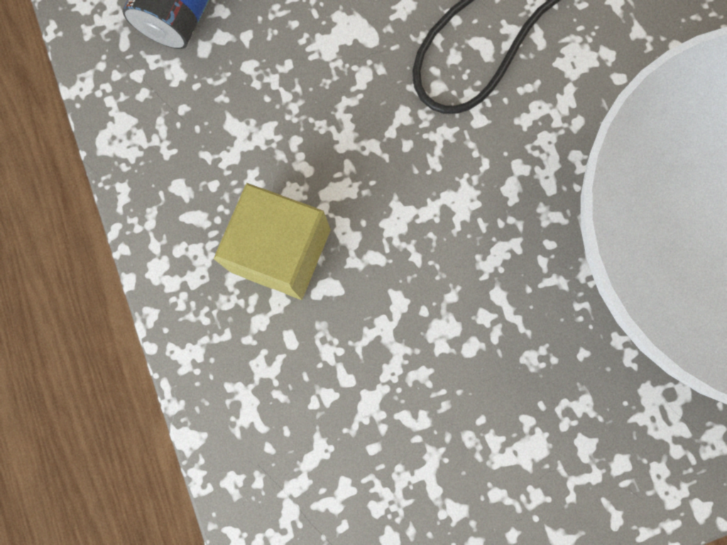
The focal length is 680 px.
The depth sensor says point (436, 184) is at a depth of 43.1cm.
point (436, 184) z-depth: 43.1cm
